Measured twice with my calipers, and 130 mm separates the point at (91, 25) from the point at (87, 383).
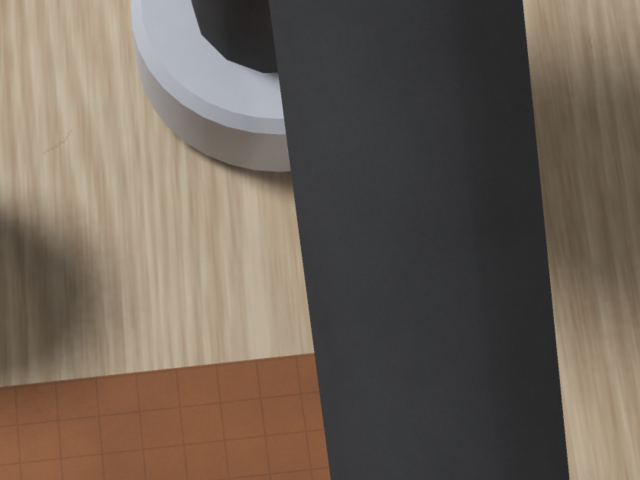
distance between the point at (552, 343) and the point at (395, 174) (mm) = 58
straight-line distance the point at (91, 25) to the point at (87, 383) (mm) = 130
